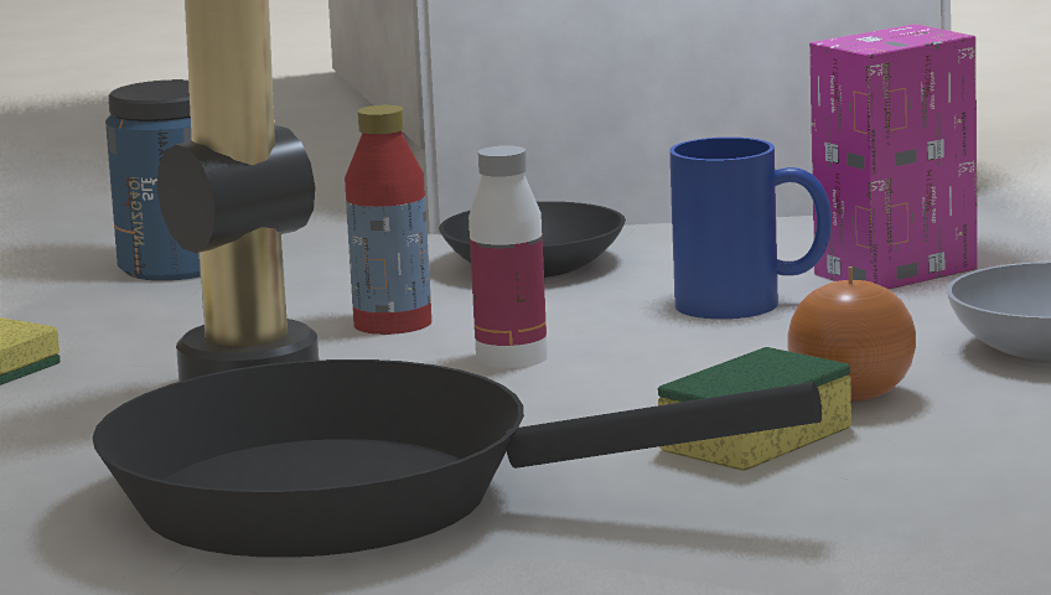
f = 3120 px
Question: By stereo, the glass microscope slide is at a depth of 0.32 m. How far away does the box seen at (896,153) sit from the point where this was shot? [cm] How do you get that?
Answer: True size ≈ 11.1 cm
Edges: (812, 158), (975, 154)
Size in pixels = √((975 - 812)² + (158 - 154)²) = 163 px
Distance from the camera = focal length · true size / size in pixels = 3120 · 11.1 / 163 = 212.5 cm
